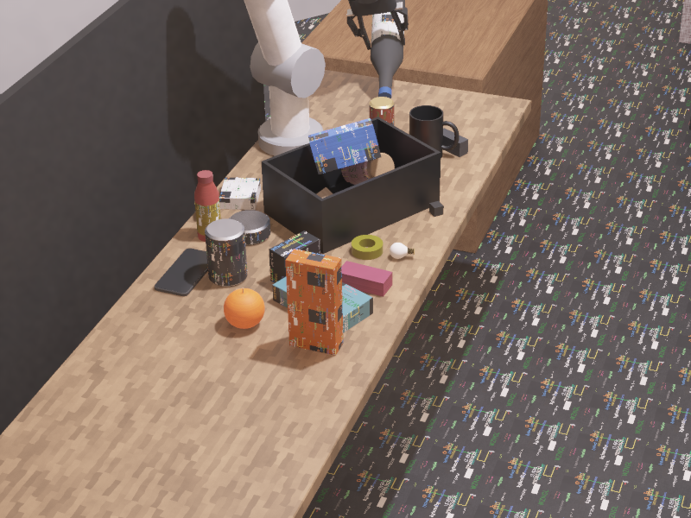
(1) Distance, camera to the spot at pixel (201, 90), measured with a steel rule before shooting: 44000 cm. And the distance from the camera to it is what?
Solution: It looks closer to 321 cm, so I'd double-check that 44000 cm.
